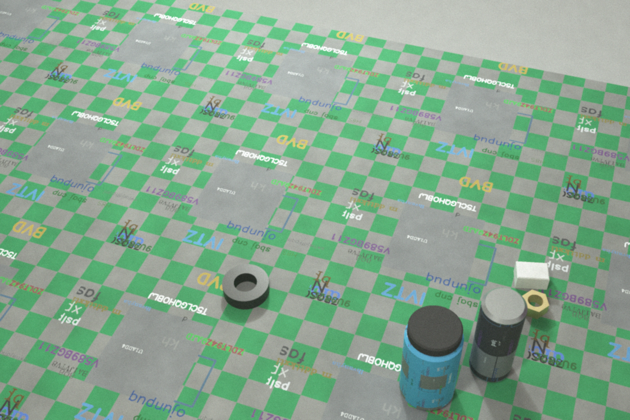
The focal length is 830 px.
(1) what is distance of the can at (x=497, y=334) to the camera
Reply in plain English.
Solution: Maybe 96.8 cm.
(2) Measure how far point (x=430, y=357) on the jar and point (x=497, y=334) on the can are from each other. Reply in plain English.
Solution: Around 8.9 cm, point to point.
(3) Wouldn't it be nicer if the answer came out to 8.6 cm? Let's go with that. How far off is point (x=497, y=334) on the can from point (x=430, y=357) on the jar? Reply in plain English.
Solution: About 8.9 cm, straight-line.
